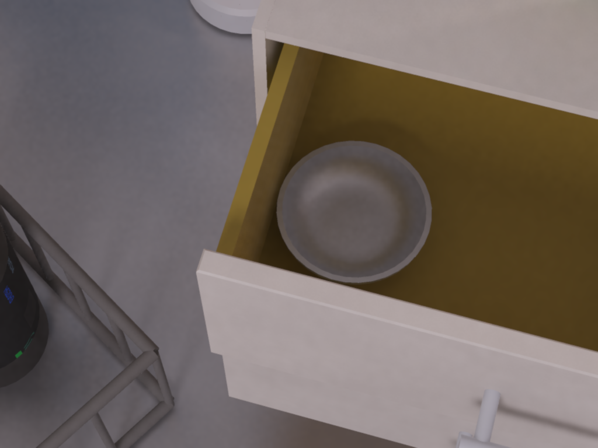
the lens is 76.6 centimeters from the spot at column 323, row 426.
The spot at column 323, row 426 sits 76.6 centimeters from the camera.
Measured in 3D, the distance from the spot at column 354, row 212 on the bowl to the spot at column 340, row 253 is 2 centimeters.
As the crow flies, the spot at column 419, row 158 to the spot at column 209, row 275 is 15.8 centimeters.
